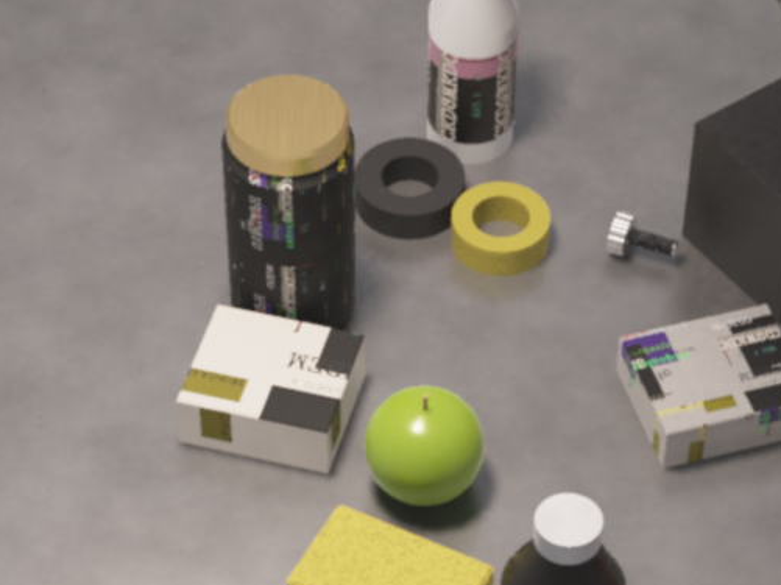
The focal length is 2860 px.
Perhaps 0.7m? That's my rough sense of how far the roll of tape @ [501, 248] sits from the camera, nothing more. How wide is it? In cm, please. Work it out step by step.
Distance ≈ 156.0 cm
Opposite edges: (452, 229), (549, 229)
Span in pixels = 549 - 452 = 97 px
True span = distance · span in pixels / focal length = 156.0 · 97 / 2860 = 5.3 cm
